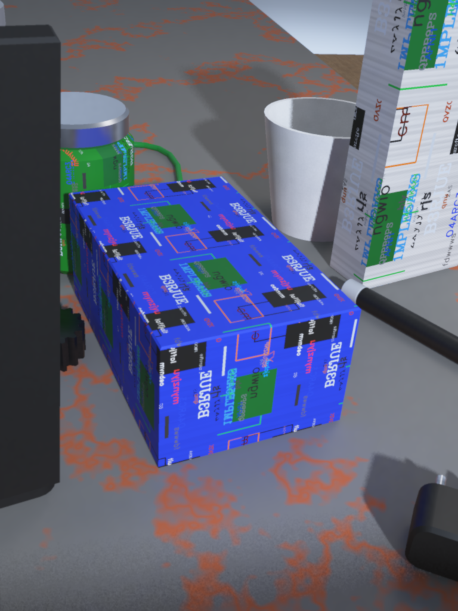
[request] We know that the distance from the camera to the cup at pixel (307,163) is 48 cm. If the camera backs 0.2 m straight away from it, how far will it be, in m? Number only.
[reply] 0.68
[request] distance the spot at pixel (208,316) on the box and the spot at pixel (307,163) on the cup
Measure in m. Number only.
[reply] 0.21
